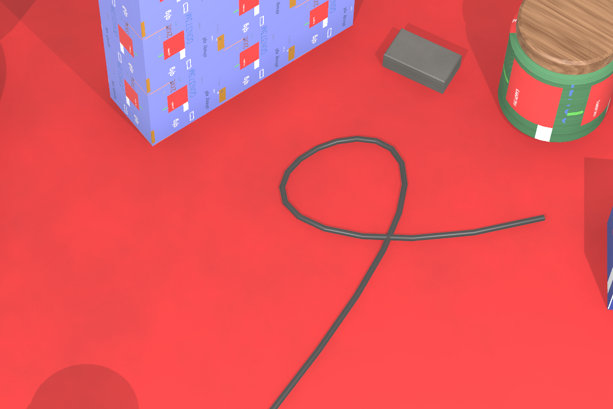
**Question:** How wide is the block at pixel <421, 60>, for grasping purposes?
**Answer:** 3.1 centimeters.

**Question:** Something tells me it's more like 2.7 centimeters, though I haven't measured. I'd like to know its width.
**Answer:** 3.1 centimeters.

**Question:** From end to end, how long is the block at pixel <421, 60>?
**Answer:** 5.3 centimeters.

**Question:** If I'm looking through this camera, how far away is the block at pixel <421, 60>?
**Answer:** 128.3 centimeters.

